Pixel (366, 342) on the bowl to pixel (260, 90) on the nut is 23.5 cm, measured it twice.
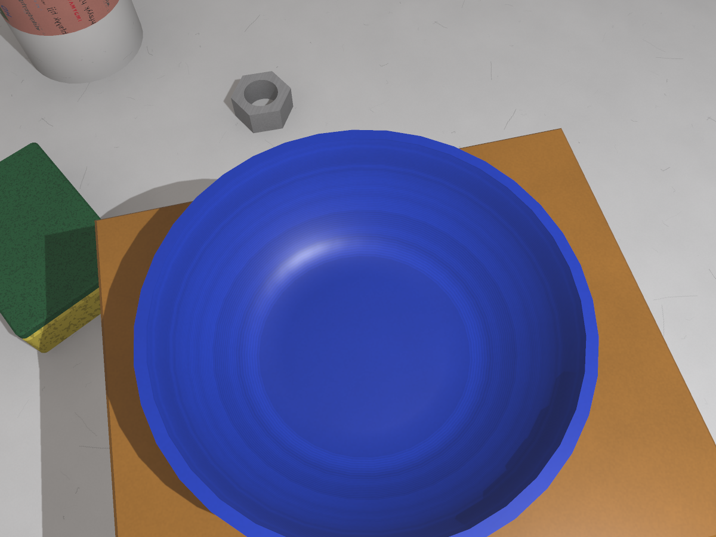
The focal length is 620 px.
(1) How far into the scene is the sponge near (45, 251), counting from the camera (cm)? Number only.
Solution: 28.5
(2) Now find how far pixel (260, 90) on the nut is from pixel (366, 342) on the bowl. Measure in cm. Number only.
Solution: 23.5
